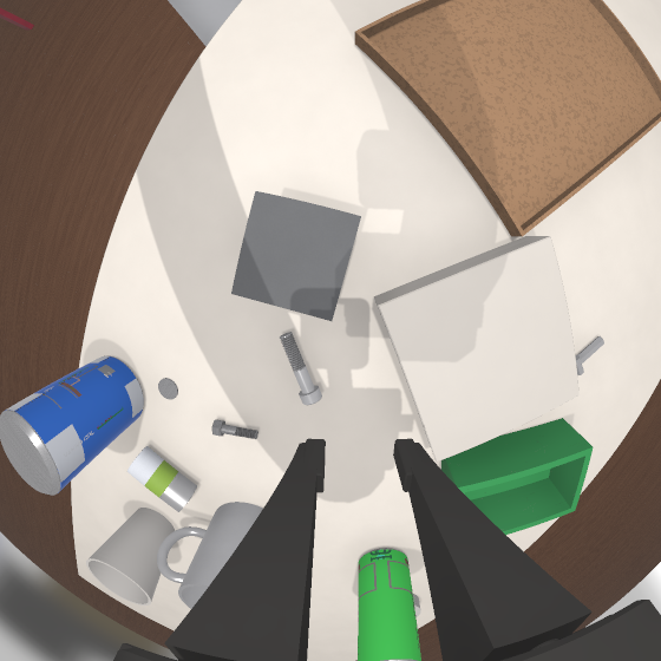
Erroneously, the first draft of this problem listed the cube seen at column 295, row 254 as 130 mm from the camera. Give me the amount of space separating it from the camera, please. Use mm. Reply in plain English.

164 mm, roughly.

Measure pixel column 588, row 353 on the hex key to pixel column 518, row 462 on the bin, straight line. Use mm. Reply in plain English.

Somewhere around 108 mm.

